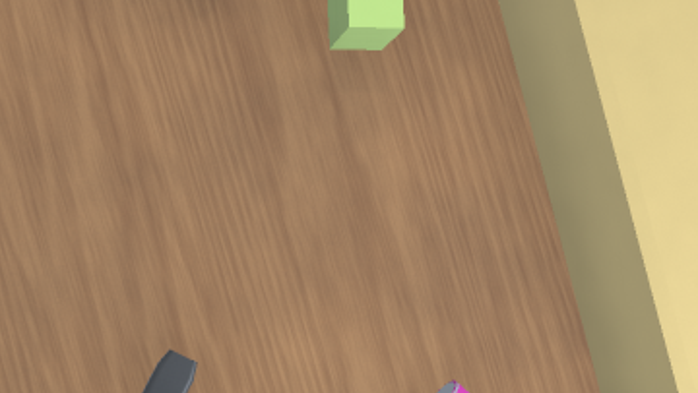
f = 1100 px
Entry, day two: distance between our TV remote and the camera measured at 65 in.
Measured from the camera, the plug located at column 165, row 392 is 14.8 in away.
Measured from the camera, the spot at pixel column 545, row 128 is 16.5 in away.
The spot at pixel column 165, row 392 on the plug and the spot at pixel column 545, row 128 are 6.7 in apart.
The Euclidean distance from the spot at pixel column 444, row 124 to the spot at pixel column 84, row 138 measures 5.3 in.
